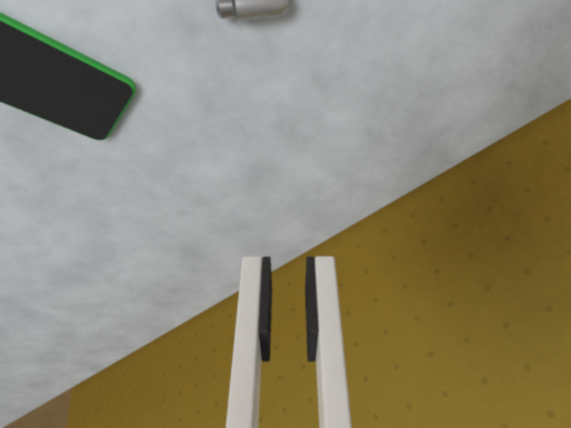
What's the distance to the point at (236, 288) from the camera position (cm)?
~65.4 centimeters
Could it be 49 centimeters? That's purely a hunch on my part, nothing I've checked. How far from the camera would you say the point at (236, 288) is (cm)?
~65.4 centimeters
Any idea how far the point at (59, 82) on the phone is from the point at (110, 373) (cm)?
~103.1 centimeters
